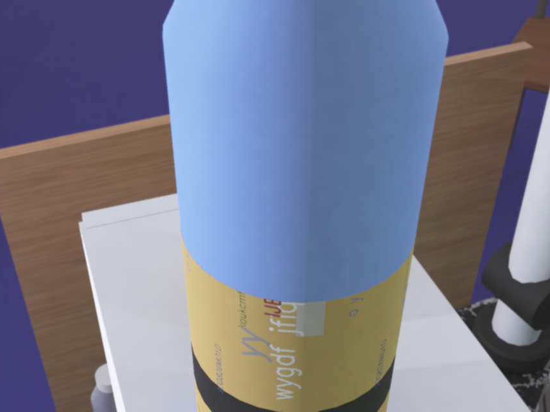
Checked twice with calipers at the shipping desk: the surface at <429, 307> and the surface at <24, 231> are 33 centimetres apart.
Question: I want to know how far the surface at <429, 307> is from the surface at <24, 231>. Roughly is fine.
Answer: It comes to 33 centimetres.

